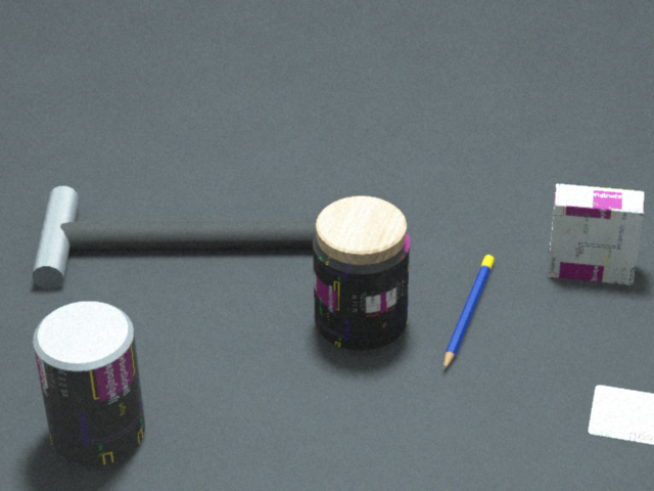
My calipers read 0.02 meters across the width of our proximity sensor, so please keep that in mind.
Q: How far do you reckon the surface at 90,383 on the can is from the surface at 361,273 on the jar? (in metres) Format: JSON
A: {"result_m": 0.233}
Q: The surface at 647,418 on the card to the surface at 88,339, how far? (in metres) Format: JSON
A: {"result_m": 0.439}
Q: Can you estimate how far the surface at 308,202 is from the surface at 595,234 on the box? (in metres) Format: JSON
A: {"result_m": 0.274}
